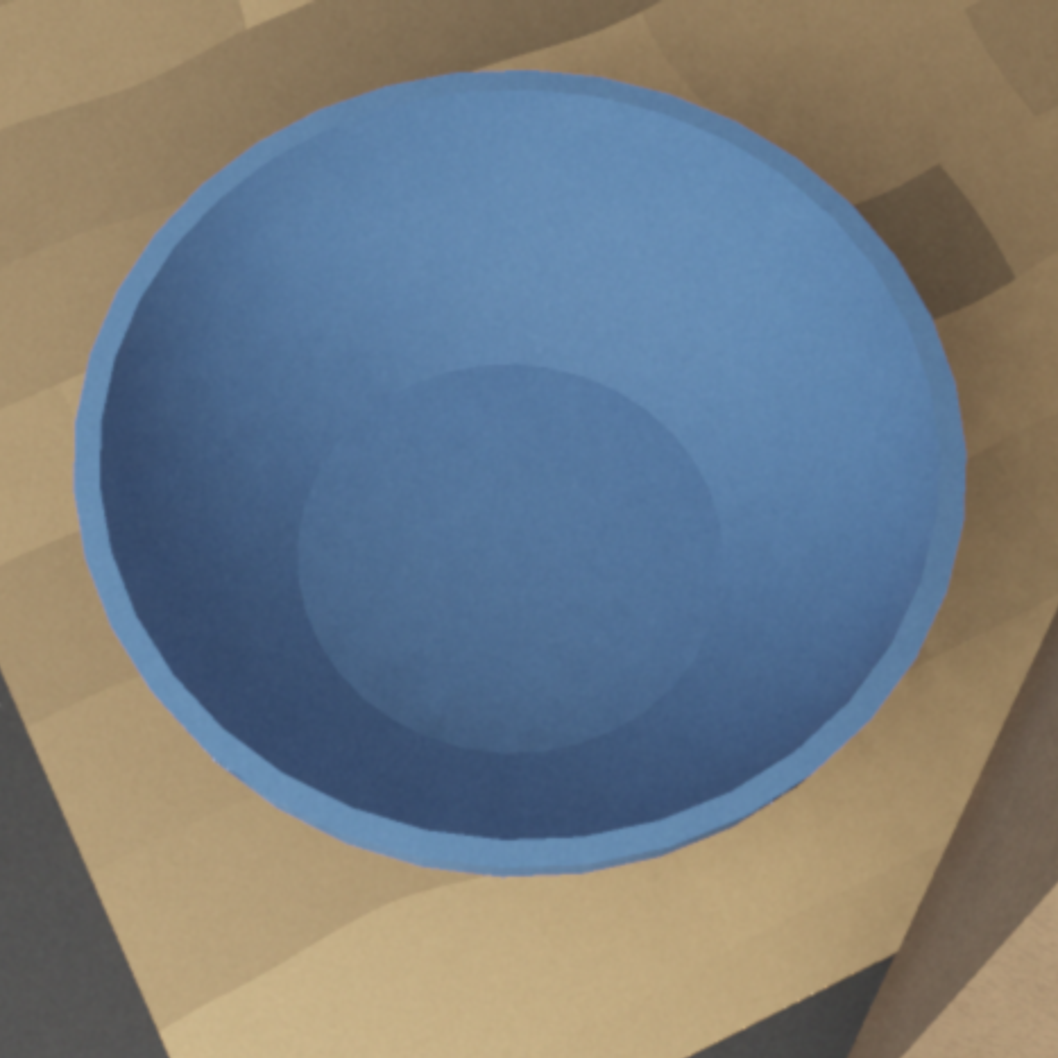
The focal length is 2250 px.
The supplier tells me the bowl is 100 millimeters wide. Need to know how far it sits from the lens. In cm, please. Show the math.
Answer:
Physical size = 10.0 cm (given)
Edge pixels: (209, 752), (825, 187)
Size in the image = √((825 - 209)² + (752 - 187)²) = 836 px
Distance from the camera = focal length × physical size / size in the image = 2250 × 10.0 / 836 = 26.9 cm
